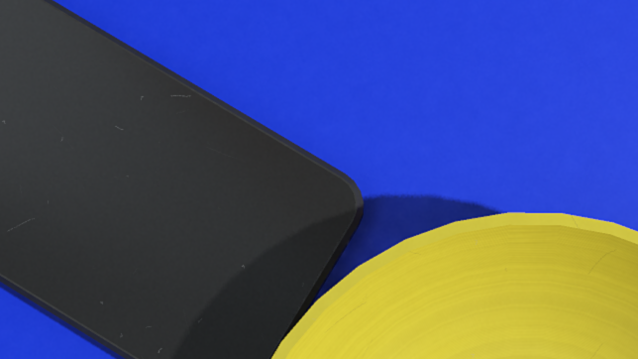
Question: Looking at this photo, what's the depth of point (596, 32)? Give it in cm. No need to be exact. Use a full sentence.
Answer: The camera sees point (596, 32) at a depth of 39 centimeters.

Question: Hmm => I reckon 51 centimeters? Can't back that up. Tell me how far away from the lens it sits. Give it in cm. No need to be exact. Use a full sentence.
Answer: The depth of point (596, 32) is 39 centimeters.

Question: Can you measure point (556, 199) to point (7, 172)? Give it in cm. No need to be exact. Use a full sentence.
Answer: Going straight from point (556, 199) to point (7, 172) covers 15 centimeters.

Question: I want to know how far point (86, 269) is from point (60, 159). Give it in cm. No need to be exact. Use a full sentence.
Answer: The 3D distance between point (86, 269) and point (60, 159) comes to 3 centimeters.

